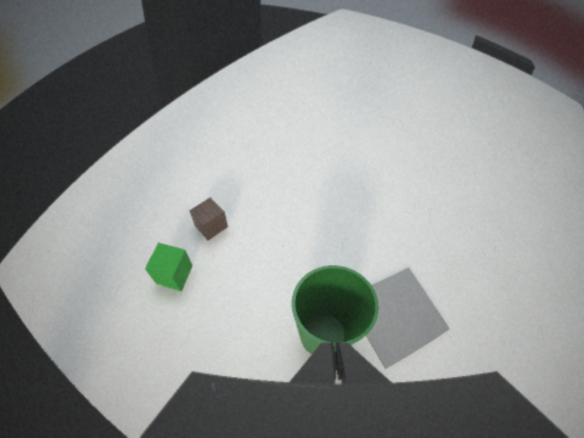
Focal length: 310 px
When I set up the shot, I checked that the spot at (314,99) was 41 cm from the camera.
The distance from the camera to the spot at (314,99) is 41 cm.
